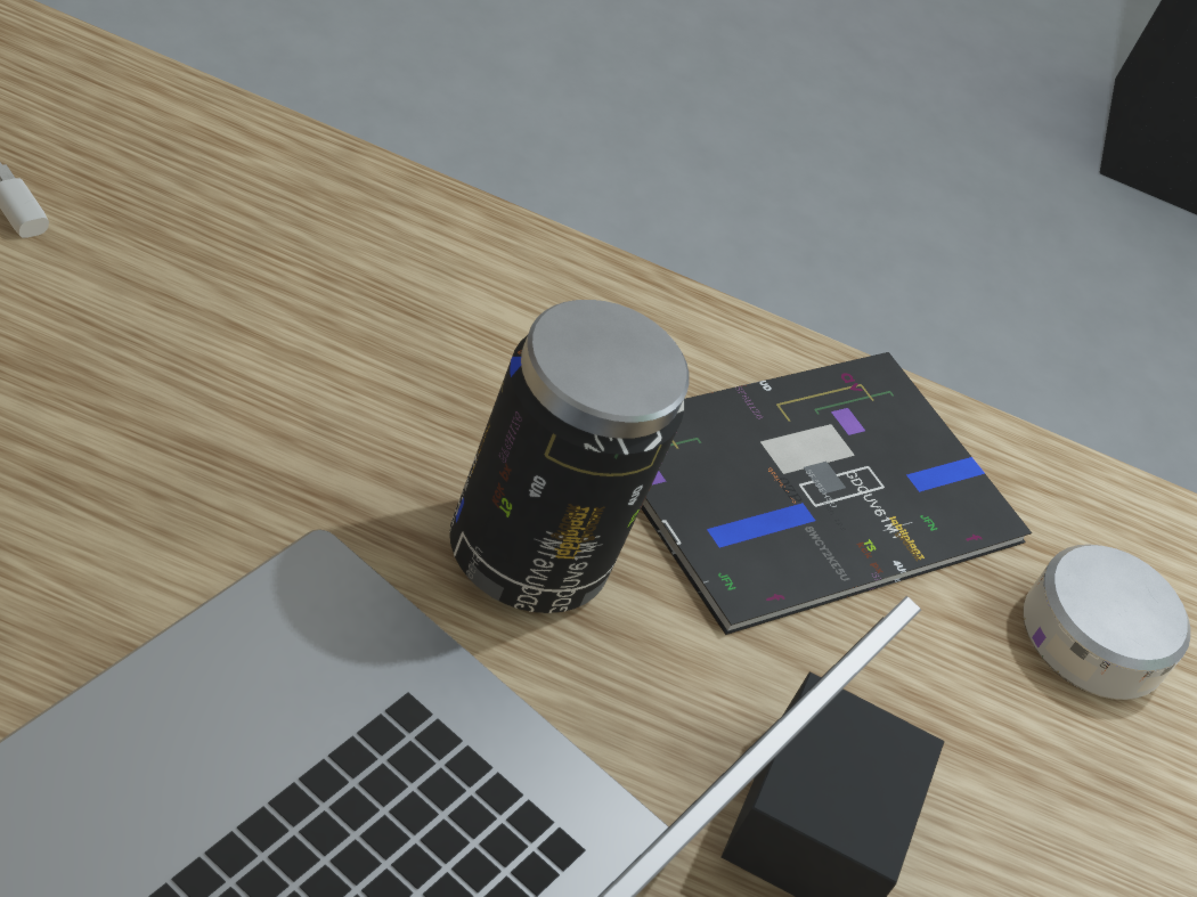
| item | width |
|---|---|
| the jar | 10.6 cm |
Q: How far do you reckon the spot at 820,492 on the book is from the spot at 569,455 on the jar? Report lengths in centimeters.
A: about 30.5 cm
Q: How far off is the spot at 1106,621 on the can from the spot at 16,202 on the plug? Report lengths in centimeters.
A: about 80.4 cm
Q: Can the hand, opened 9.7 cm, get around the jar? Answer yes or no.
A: no
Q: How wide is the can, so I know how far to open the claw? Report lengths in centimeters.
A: about 10.7 cm
